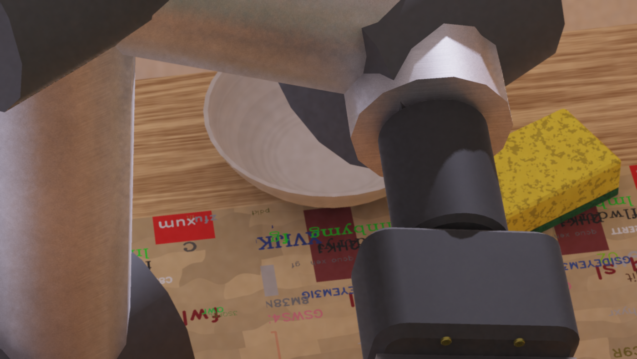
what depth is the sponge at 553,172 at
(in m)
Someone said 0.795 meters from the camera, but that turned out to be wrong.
1.637 meters.
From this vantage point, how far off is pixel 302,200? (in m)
1.615 meters.
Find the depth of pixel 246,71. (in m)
1.196 meters.
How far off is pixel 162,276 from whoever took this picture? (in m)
1.621 meters.
